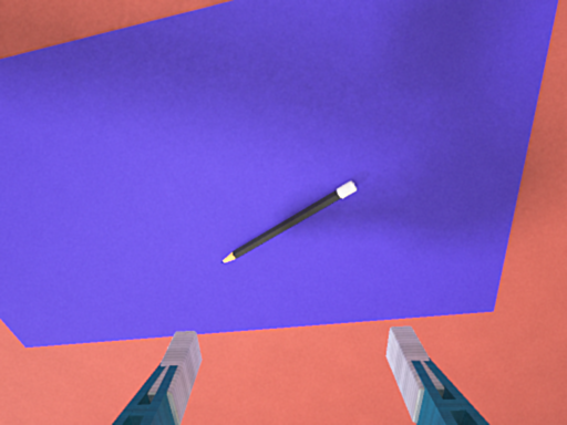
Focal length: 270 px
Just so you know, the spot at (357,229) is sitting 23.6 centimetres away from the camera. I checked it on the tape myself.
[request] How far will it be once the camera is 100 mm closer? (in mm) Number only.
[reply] 136
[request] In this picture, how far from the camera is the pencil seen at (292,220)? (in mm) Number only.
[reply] 227
